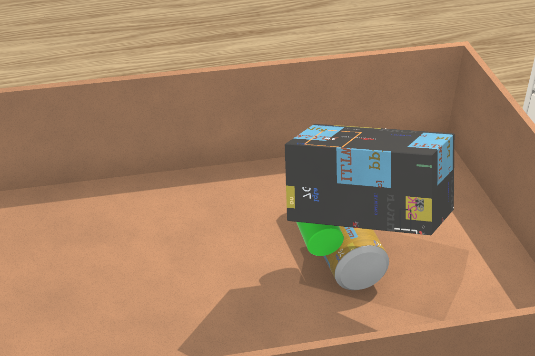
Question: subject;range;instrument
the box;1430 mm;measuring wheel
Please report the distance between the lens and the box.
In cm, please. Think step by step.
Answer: Distance from the camera = 143.0 cm (as stated)
No estimate is needed, so the answer is 143.0 cm.
